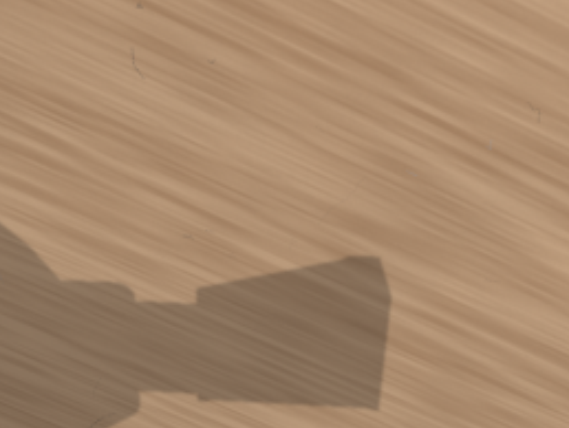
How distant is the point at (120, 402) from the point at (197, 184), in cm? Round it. roughly 7 centimeters
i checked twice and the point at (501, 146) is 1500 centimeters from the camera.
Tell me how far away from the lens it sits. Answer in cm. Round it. I think there's been a mix-up: it looks like 21 centimeters, not 1500 centimeters.
